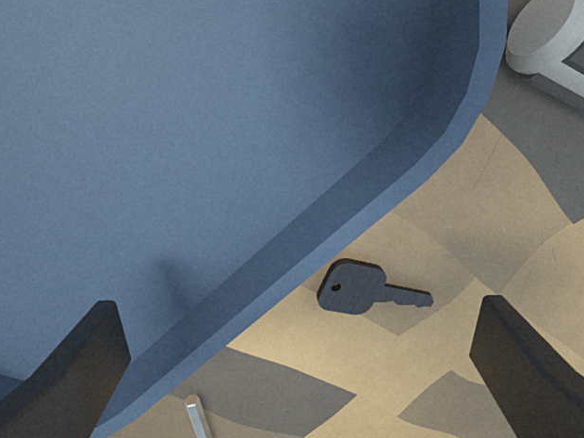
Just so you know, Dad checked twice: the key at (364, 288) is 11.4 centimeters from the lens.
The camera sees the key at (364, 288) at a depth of 11.4 centimeters.
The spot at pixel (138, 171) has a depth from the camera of 8.4 centimeters.
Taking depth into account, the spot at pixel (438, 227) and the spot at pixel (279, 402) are 8.9 centimeters apart.
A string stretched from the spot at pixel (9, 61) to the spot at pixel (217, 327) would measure 7.1 centimeters.
